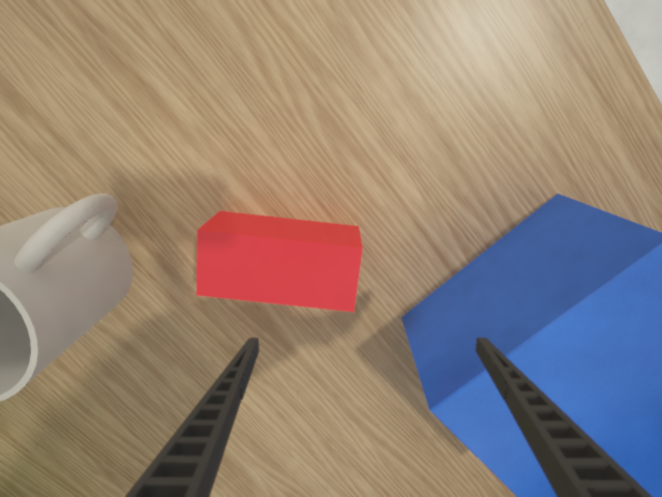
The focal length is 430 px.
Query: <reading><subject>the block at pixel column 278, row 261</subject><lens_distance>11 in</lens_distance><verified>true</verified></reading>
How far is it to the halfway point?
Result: 5.5 in
